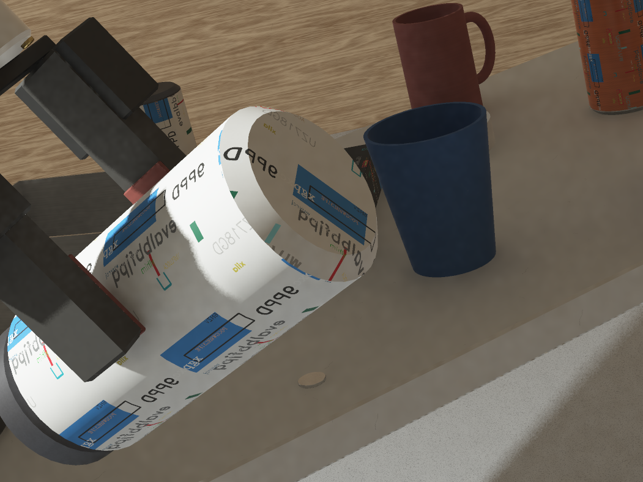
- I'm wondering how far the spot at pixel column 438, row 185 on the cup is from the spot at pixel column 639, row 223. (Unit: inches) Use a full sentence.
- The segment joining the spot at pixel column 438, row 185 on the cup and the spot at pixel column 639, row 223 has a length of 6.1 in.
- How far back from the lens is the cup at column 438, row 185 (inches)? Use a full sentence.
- The depth of the cup at column 438, row 185 is 37.9 in.
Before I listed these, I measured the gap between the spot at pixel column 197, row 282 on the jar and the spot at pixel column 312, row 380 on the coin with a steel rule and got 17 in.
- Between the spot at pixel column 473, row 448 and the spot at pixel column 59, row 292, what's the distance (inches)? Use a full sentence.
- The spot at pixel column 473, row 448 and the spot at pixel column 59, row 292 are 67.4 in apart.
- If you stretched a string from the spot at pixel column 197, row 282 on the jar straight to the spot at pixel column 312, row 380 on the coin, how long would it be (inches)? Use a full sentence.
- A string stretched from the spot at pixel column 197, row 282 on the jar to the spot at pixel column 312, row 380 on the coin would measure 17 in.
